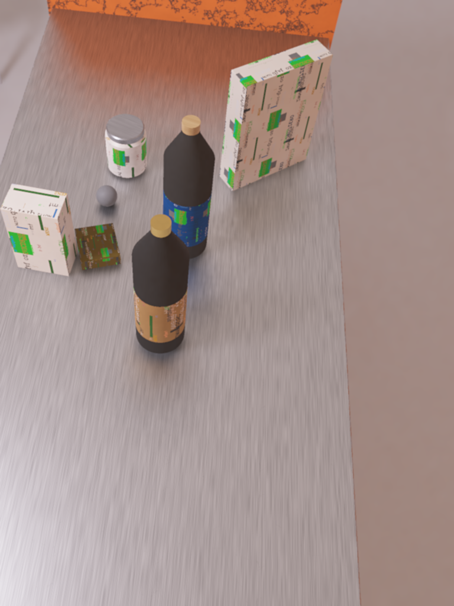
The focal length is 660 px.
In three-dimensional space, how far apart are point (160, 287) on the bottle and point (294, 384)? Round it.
32 cm
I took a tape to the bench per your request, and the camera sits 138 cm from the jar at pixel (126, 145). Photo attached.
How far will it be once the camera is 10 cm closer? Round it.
128 cm
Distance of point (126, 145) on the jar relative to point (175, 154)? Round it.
28 cm
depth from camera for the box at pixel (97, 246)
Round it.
132 cm
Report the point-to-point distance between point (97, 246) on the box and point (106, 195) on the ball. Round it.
13 cm
